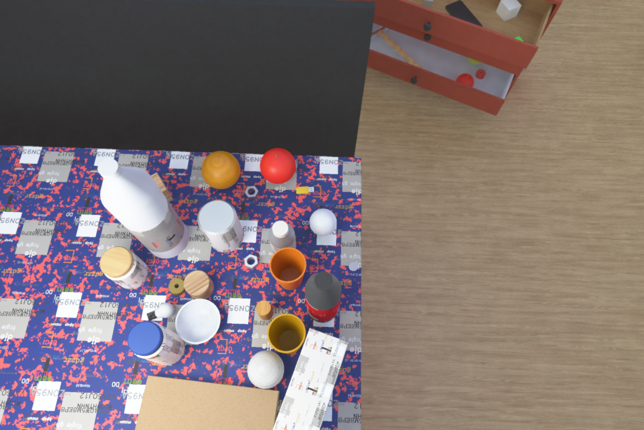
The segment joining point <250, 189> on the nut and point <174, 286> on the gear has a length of 25.7 cm.
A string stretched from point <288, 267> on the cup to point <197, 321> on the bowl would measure 20.5 cm.
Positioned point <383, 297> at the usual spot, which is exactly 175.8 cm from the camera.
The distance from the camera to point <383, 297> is 175.8 cm.
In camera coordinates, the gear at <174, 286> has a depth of 94 cm.
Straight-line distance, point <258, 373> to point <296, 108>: 74.4 cm.
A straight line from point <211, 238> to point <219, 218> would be 4.3 cm long.
